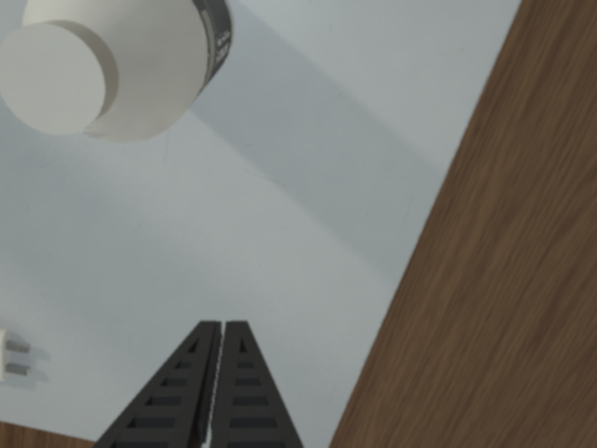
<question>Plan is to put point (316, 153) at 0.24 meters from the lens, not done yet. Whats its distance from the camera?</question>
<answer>0.335 meters.</answer>
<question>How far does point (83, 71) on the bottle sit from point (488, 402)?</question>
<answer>I'd say 1.591 meters.</answer>
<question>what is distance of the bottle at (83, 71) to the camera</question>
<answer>It's about 0.141 meters away.</answer>
